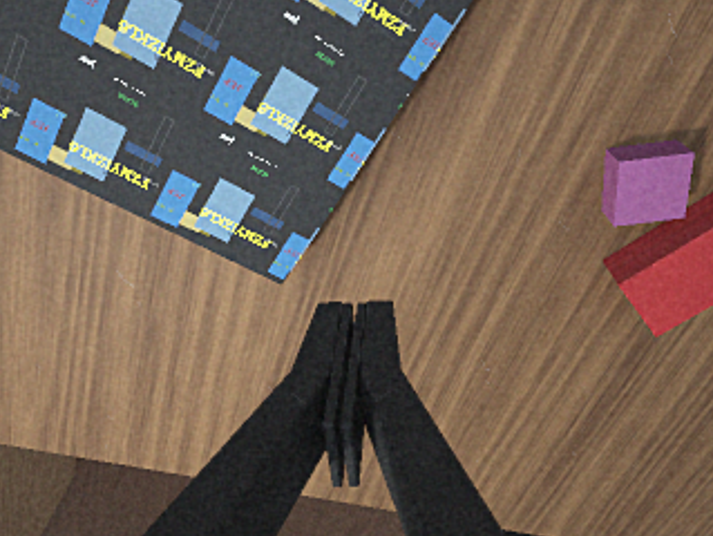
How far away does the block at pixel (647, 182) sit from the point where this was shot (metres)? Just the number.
0.221
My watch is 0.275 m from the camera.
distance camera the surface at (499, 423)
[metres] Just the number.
0.327
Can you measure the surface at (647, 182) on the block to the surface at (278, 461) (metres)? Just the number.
0.203
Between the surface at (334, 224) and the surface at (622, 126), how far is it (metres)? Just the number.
0.136
